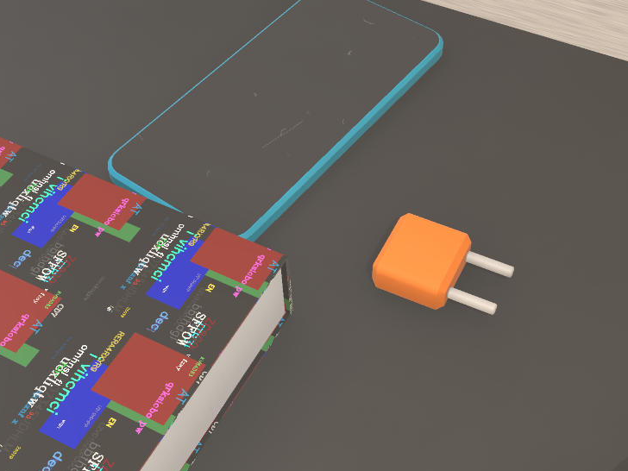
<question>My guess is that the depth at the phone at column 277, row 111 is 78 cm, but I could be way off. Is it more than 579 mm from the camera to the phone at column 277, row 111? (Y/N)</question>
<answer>N</answer>
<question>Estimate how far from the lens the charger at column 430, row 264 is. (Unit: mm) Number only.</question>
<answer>364</answer>
